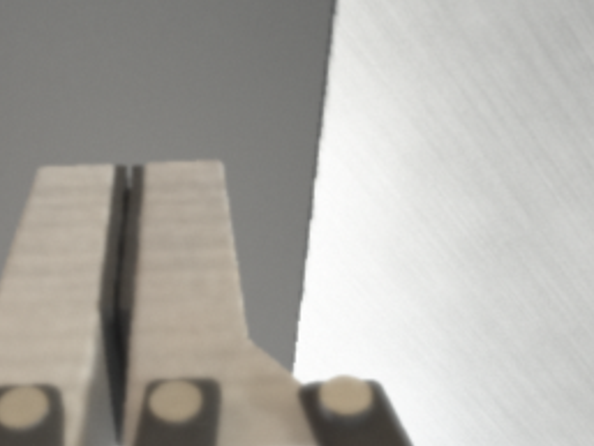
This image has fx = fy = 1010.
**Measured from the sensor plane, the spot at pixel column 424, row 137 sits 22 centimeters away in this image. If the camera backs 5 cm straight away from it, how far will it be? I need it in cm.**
27

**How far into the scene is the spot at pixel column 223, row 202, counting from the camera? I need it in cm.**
12

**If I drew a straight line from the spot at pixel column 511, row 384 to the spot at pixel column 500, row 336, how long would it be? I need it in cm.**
1.8

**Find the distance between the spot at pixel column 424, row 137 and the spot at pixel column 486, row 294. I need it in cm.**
5

